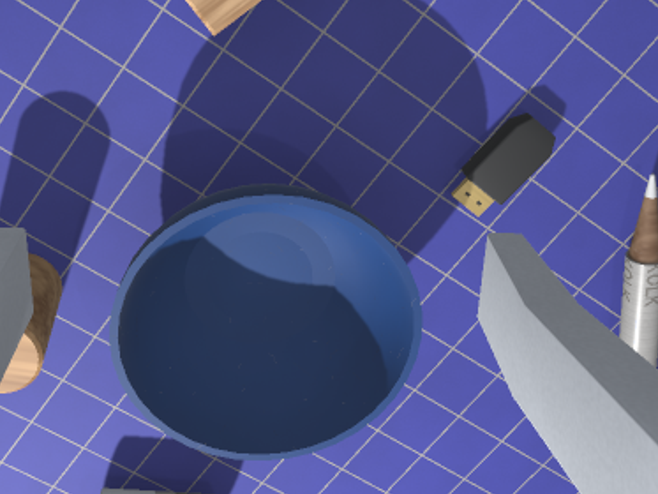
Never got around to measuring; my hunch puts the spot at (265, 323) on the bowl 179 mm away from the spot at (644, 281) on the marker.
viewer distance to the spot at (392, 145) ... 321 mm.
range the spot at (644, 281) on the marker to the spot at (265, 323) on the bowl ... 149 mm.
